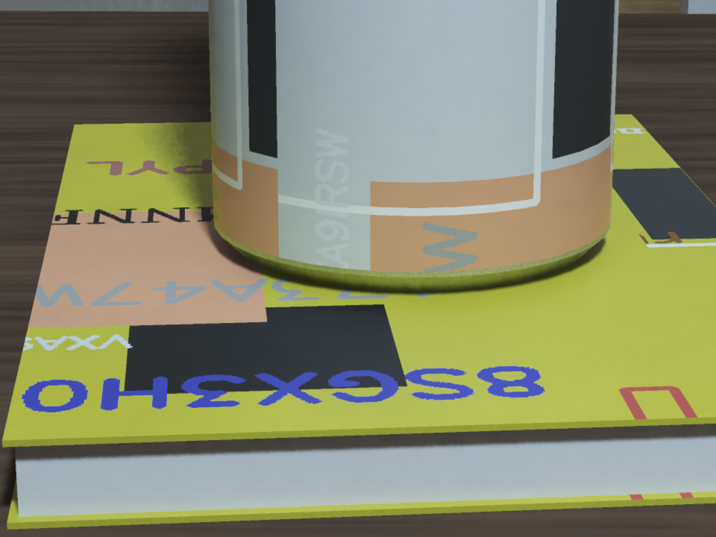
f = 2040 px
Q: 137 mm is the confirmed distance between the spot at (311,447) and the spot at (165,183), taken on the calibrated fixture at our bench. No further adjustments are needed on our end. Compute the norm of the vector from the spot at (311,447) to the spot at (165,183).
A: 137 mm
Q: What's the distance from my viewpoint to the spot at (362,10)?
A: Approximately 333 mm
